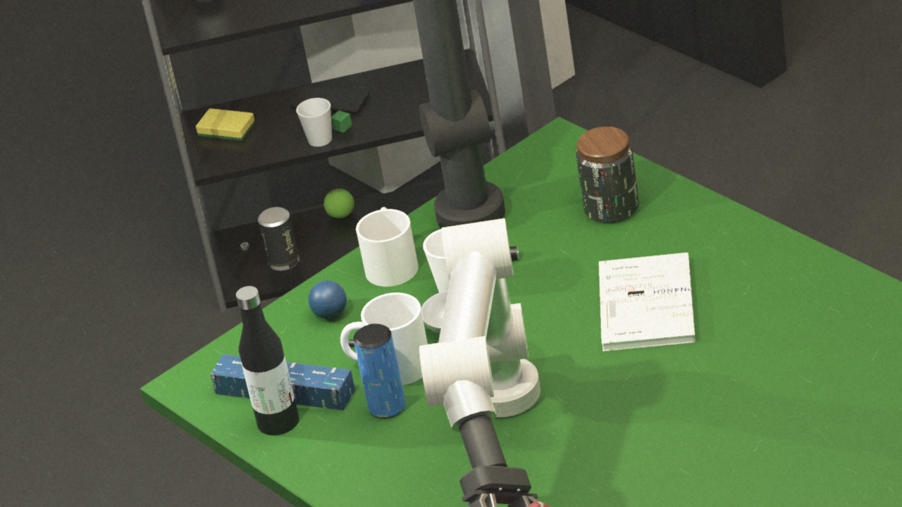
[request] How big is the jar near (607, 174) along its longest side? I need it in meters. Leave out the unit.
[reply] 0.14
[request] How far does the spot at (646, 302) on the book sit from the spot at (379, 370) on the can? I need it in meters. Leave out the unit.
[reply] 0.42
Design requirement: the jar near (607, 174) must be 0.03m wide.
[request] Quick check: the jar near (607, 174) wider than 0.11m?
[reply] no
